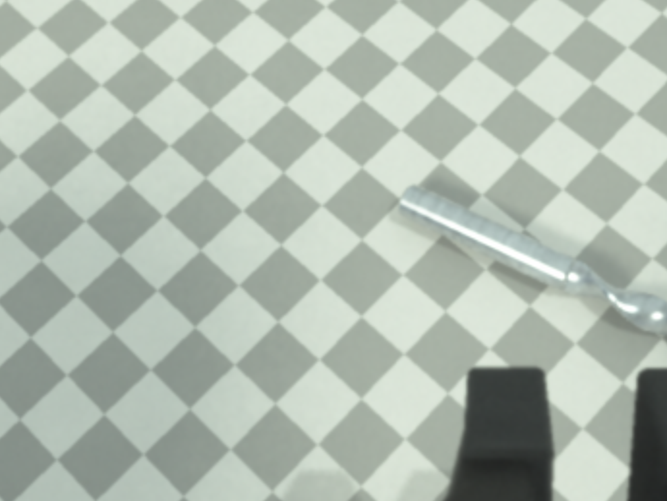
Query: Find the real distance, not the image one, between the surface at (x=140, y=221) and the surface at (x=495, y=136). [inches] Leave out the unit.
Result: 2.5
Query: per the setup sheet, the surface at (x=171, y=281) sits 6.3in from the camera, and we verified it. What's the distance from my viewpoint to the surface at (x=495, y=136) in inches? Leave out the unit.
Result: 6.2
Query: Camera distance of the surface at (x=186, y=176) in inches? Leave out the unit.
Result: 6.6
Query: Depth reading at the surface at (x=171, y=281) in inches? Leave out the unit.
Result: 6.3
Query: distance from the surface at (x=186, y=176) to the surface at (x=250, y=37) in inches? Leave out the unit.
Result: 1.2
